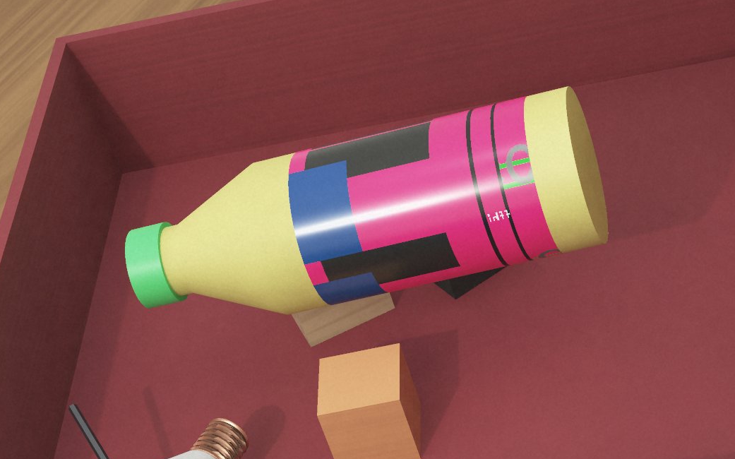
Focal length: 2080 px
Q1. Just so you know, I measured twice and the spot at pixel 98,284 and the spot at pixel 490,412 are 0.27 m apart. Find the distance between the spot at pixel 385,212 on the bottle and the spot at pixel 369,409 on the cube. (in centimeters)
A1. 9.1 centimetres

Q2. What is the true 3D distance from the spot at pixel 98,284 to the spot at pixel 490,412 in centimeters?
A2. 27 centimetres

